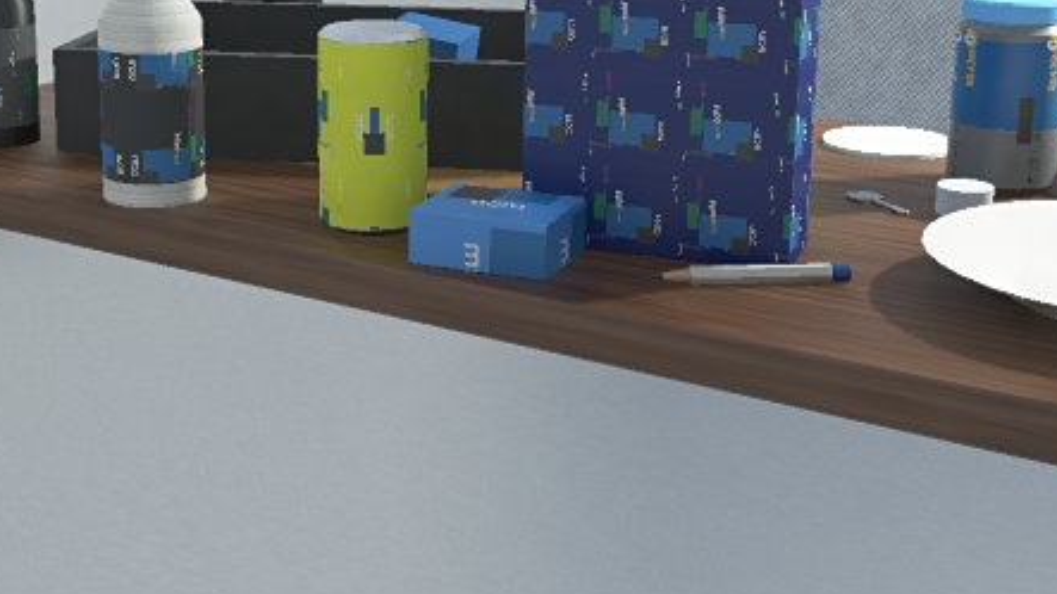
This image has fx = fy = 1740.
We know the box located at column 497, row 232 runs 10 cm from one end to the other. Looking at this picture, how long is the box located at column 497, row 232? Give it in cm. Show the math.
True size = 10.0 cm (from the question)
Answer: 10.0 cm
